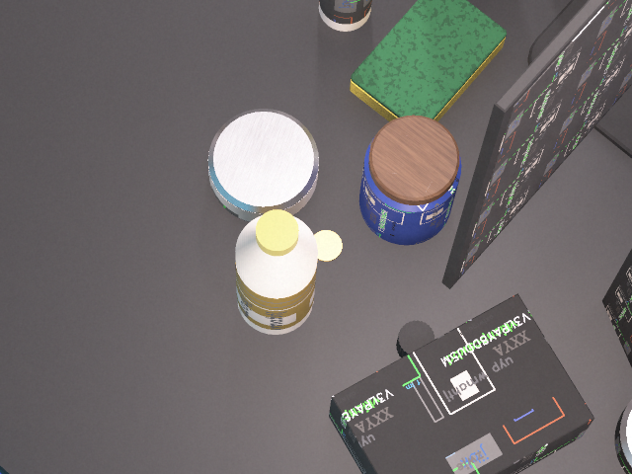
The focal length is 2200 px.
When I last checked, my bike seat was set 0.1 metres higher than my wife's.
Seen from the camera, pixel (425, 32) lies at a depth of 1.73 metres.
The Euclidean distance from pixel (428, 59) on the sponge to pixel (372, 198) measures 0.14 metres.
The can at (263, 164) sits 1.68 metres from the camera.
